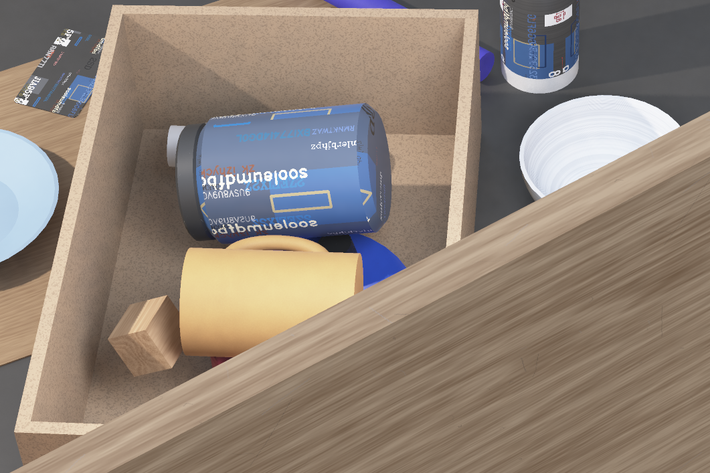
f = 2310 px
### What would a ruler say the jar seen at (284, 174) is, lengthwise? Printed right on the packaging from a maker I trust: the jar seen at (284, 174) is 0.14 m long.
0.14 m

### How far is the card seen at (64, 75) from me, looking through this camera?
1.68 m

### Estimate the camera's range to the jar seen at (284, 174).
1.45 m

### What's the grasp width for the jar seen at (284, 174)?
0.08 m

